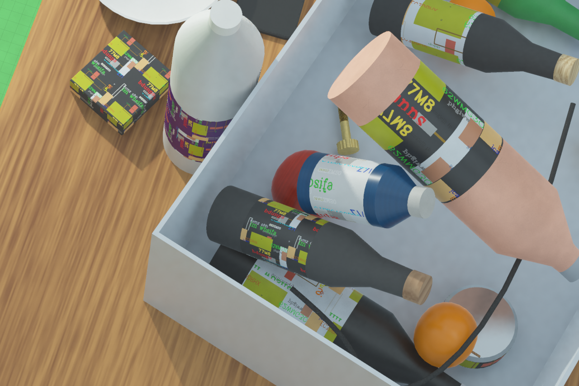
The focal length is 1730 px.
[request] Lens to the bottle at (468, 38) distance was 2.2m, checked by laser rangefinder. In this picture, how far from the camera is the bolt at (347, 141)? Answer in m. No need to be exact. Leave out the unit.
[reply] 2.3
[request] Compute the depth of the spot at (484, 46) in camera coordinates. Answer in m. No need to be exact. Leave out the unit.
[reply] 2.2
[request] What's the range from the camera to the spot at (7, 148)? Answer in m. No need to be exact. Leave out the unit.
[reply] 2.2
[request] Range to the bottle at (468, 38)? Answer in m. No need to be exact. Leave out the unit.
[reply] 2.2
